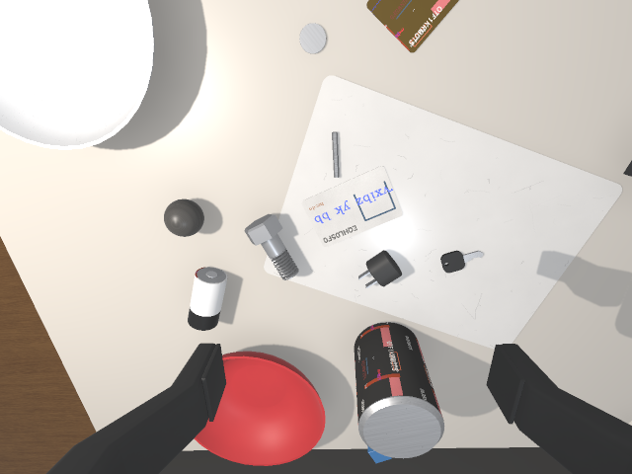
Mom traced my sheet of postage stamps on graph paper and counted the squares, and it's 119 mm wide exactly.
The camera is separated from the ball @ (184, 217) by 310 mm.
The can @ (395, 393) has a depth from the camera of 283 mm.
